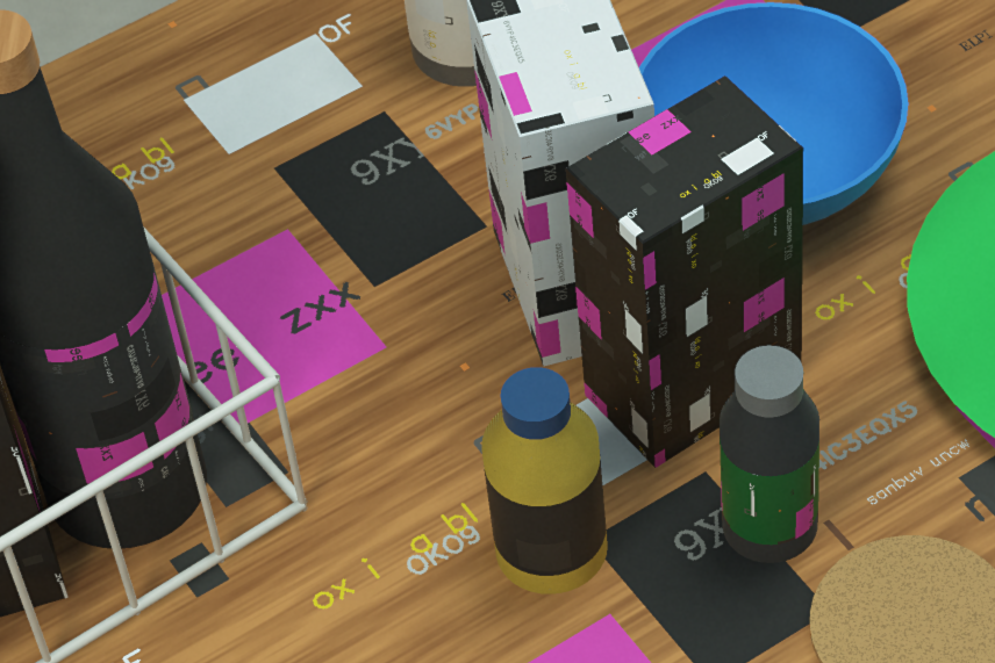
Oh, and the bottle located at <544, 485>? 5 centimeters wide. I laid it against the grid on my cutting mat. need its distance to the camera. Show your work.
Real span = 5.0 cm (given)
Endpoints: (487, 486), (601, 474)
Span in the image = √((601 - 487)² + (486 - 474)²) = 115 px
Focal length ≈ 3010 px
Distance = focal length · real span / span in the image = 3010 · 5.0 / 115 = 130.9 cm
